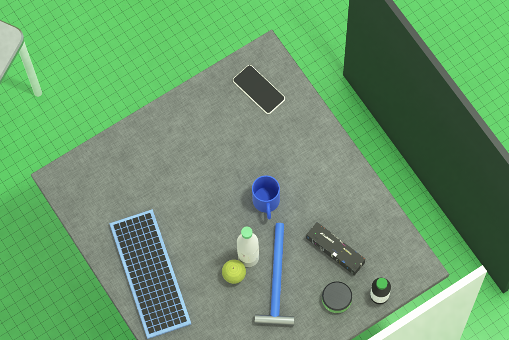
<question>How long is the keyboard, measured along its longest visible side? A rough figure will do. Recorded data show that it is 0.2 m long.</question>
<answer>0.2 m, going by the figure you gave.</answer>
